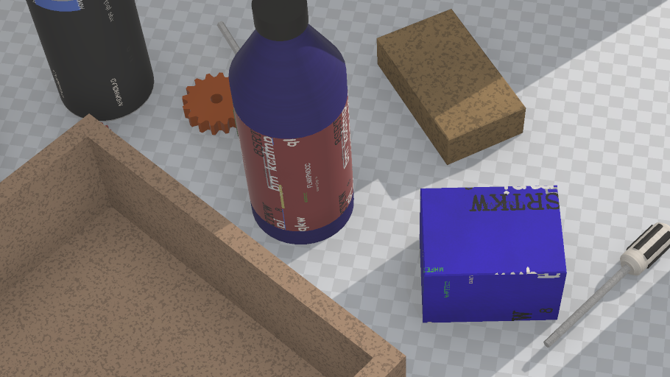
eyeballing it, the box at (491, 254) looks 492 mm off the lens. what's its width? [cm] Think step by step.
Depth ≈ 74.2 cm
Edge pixels: (420, 255), (564, 252)
Size in the image = √((564 − 420)² + (255 − 252)²) = 144 px
Focal length ≈ 1250 px
Actual size = depth × size in the image / focal length = 74.2 × 144 / 1250 = 8.5 cm
